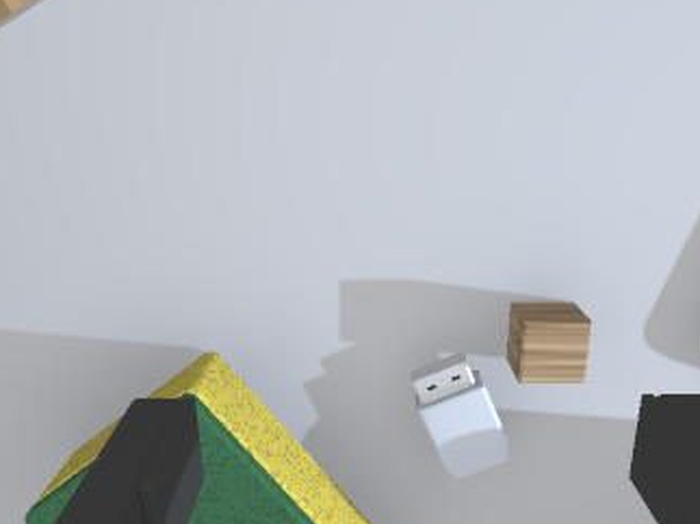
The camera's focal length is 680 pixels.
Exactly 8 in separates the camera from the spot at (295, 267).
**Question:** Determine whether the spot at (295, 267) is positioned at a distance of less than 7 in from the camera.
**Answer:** No.

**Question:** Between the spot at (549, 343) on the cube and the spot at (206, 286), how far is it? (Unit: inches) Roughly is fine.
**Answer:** ~4 in.

